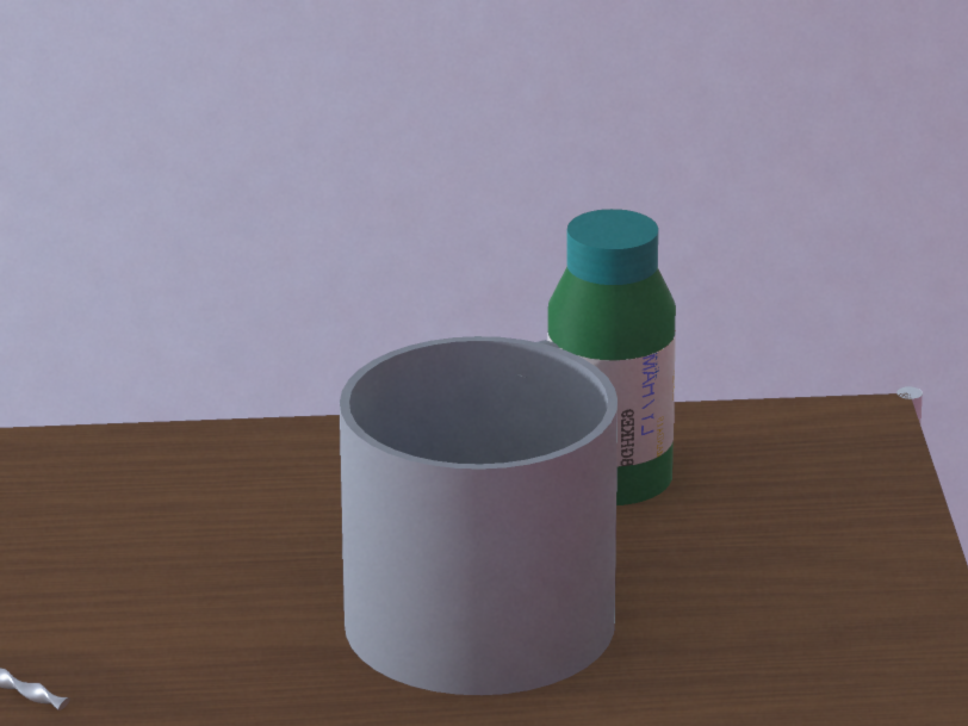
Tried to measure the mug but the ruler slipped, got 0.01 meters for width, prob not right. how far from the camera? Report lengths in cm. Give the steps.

True size ≈ 8.4 cm
Endpoints: (342, 515), (615, 515)
Size in pixels = 615 - 342 = 273 px
Focal length ≈ 4250 px
Distance from the camera = focal length × true size / size in pixels = 4250 × 8.4 / 273 = 130.8 cm
